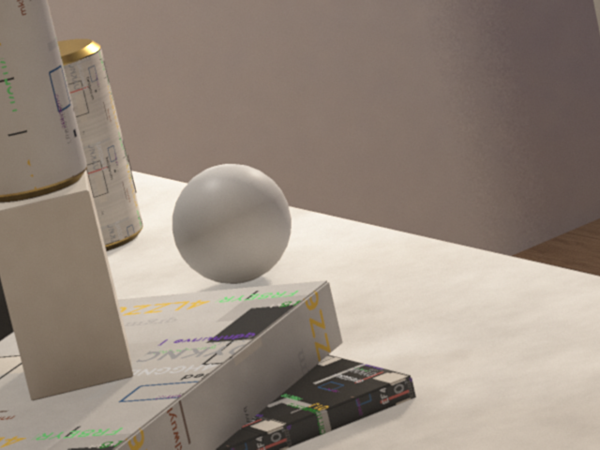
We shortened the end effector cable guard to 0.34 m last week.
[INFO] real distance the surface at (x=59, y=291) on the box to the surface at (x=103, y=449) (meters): 0.11
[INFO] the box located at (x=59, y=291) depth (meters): 1.54
